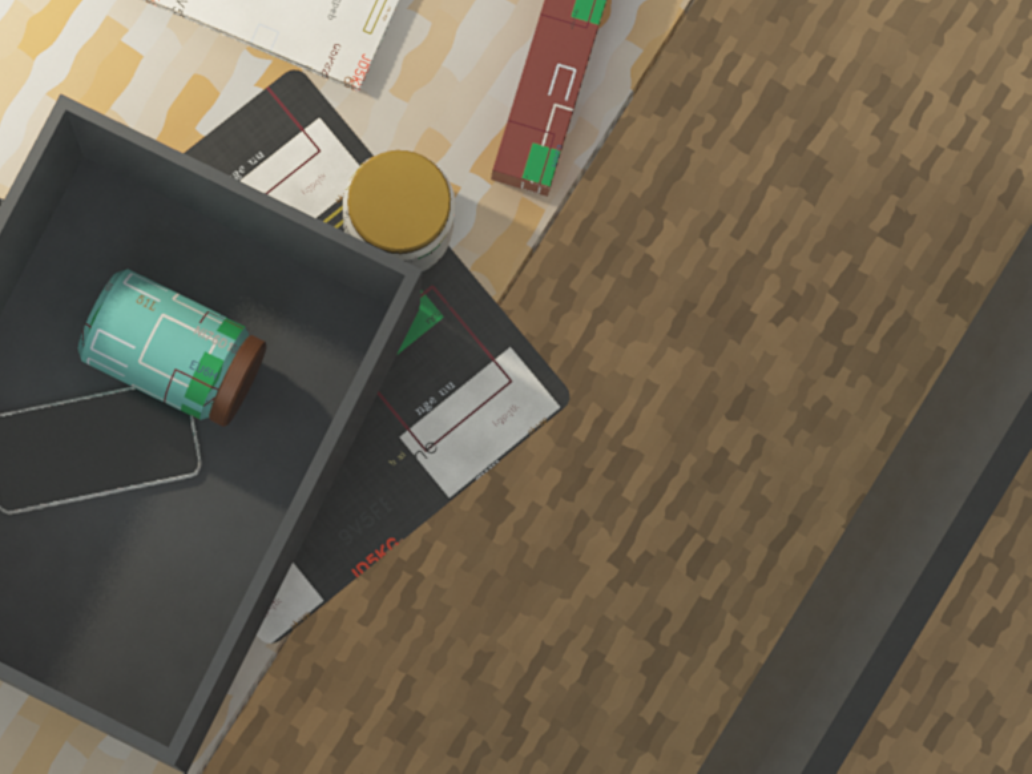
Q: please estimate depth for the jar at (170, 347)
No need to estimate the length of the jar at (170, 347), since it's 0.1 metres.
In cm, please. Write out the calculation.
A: True size = 10.0 cm, as given
Endpoints: (94, 309), (250, 386)
Apparent size = √((250 − 94)² + (386 − 309)²) = 174 px
Focal length ≈ 3590 px
Depth = focal length × true size ÷ apparent size = 3590 × 10.0 ÷ 174 = 206.3 cm
